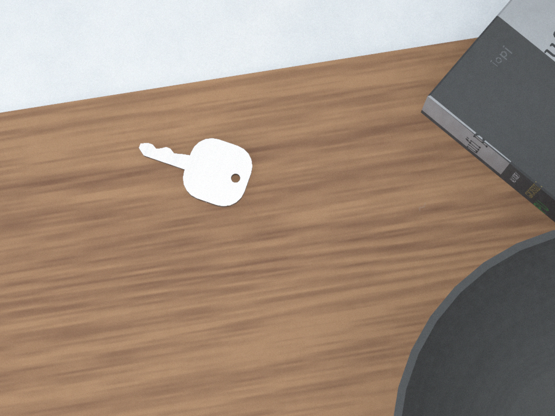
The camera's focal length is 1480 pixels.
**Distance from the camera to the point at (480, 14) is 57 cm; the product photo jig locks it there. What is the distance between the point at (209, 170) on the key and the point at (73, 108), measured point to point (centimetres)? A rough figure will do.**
around 6 cm

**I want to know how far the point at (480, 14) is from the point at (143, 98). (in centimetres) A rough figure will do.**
around 13 cm

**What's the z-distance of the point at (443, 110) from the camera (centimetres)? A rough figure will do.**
around 54 cm

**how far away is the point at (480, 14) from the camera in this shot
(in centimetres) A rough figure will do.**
57 cm

